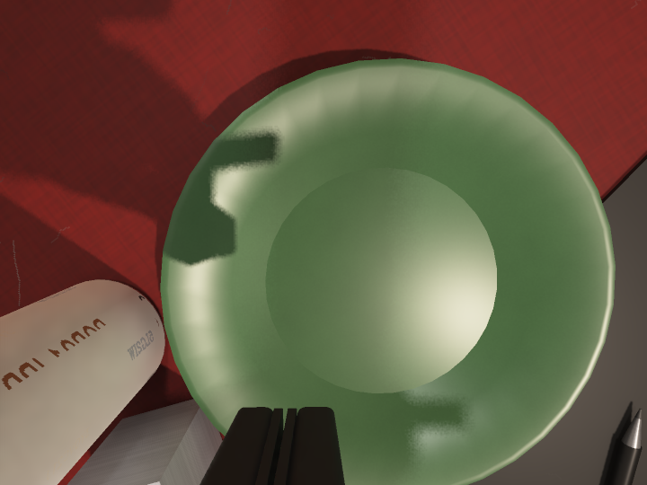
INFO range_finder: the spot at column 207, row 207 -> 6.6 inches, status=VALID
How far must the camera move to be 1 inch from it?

5.6 inches.

